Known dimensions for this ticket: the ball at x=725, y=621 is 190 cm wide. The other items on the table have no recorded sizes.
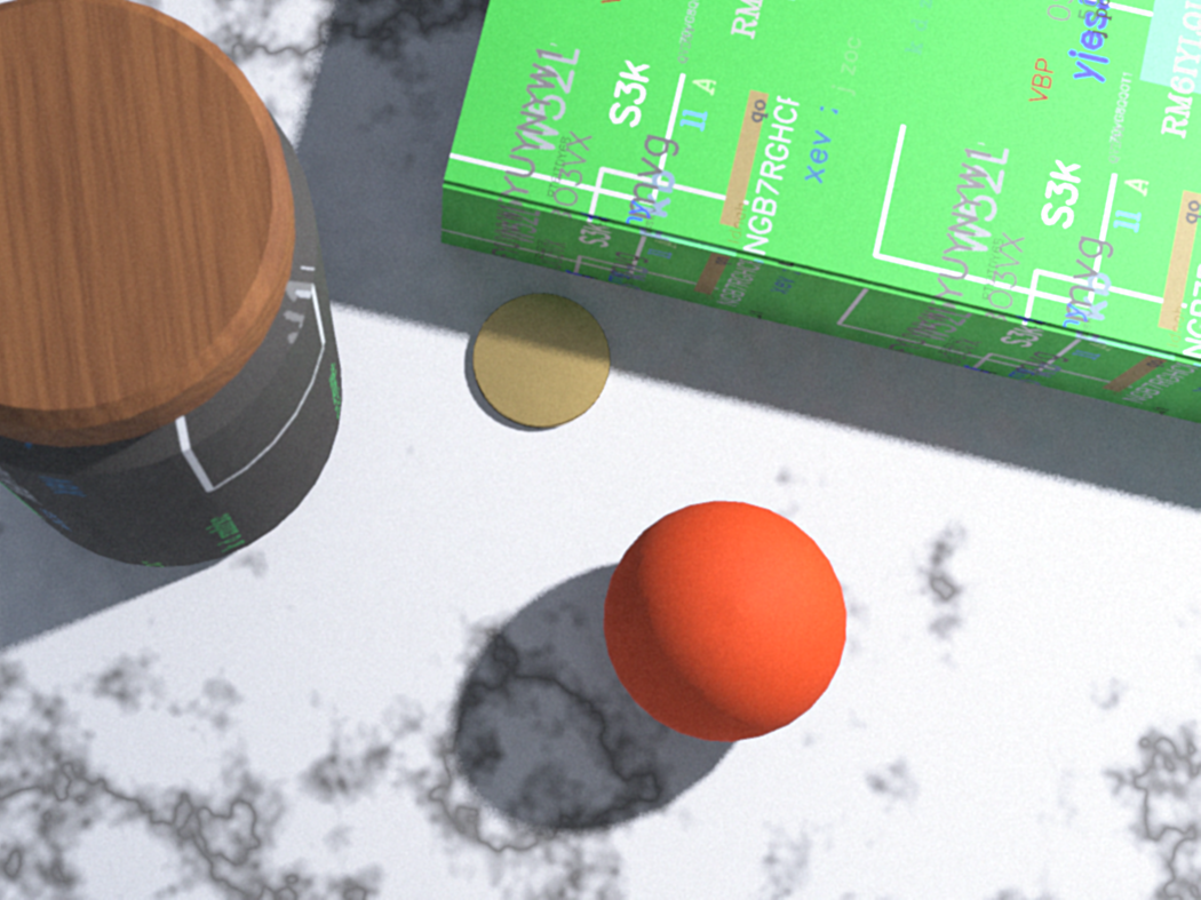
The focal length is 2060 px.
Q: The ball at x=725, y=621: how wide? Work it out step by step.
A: 190 cm can't be right, so I'll go by the picture.
Distance ≈ 33.2 cm
Edge pixels: (633, 541), (816, 701)
Span in the image = √((816 − 633)² + (701 − 541)²) = 243 px
Physical span = distance × span in the image / focal length = 33.2 × 243 / 2060 = 3.9 cm
